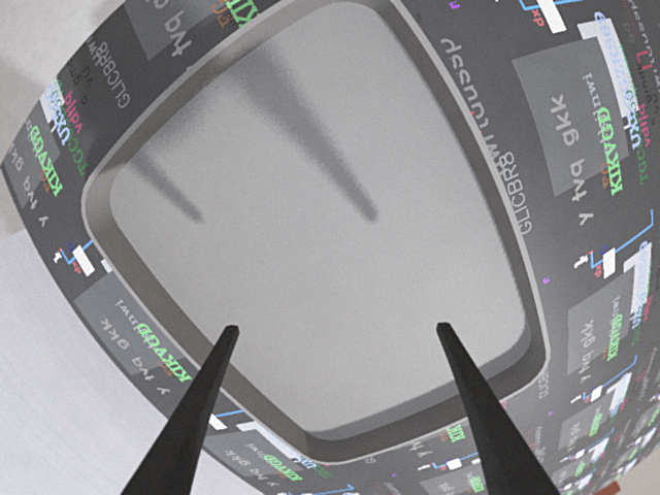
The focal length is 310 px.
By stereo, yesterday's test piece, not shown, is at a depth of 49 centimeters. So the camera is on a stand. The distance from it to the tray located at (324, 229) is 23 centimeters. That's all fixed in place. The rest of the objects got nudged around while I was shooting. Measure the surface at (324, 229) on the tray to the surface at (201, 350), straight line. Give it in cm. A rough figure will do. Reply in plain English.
The surface at (324, 229) on the tray and the surface at (201, 350) are 16 centimeters apart.
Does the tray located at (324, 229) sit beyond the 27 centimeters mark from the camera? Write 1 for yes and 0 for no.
0
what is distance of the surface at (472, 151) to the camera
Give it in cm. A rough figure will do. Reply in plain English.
The range from the camera to the surface at (472, 151) is 19 centimeters.
